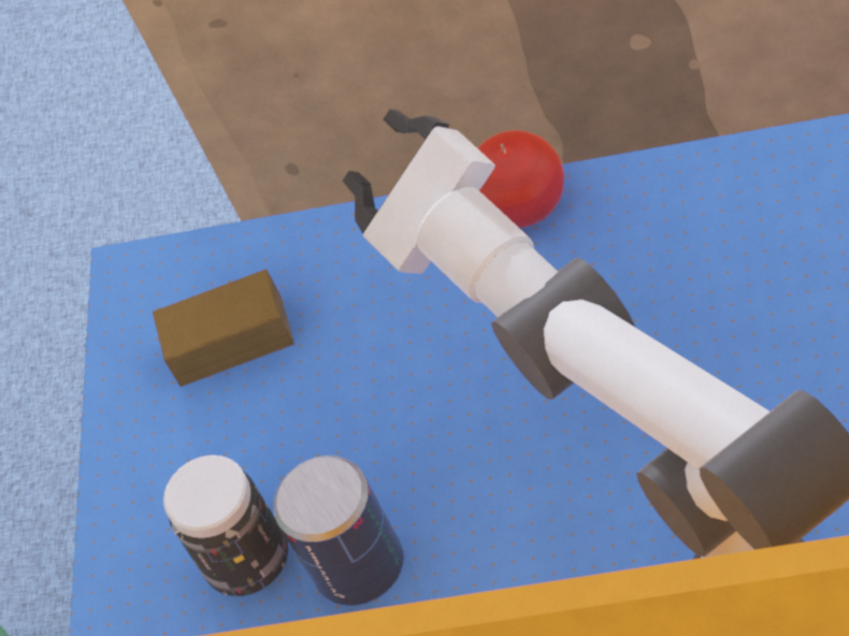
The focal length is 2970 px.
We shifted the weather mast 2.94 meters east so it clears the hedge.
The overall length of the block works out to 0.11 meters.
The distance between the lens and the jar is 2.24 meters.
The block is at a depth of 2.42 meters.
